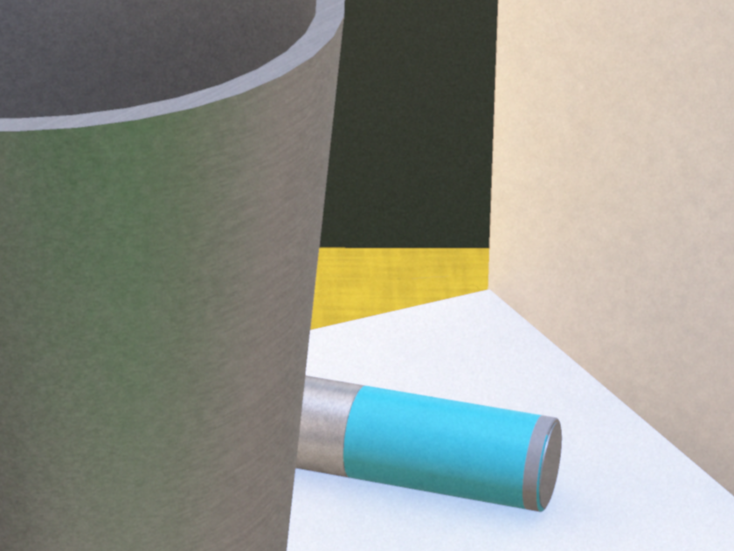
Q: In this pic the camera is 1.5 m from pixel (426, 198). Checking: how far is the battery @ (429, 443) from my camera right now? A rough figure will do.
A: Depth: 0.33 m.
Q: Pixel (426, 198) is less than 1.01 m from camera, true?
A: No
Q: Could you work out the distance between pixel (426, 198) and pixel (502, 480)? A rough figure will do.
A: 1.18 m
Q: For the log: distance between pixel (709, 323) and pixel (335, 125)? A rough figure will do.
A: 1.15 m
